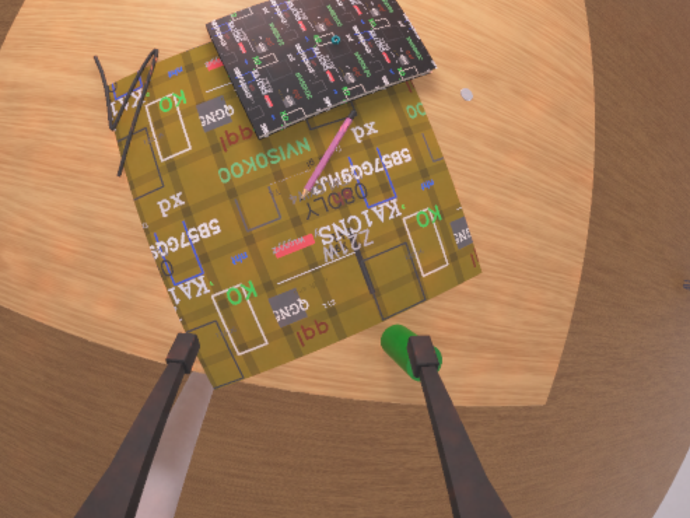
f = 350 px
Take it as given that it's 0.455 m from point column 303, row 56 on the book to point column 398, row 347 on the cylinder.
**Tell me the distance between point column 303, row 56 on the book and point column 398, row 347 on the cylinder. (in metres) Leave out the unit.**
0.455

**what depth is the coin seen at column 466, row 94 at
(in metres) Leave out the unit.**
0.55

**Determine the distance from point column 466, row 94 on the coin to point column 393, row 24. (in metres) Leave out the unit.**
0.178

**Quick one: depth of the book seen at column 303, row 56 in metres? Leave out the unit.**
0.469

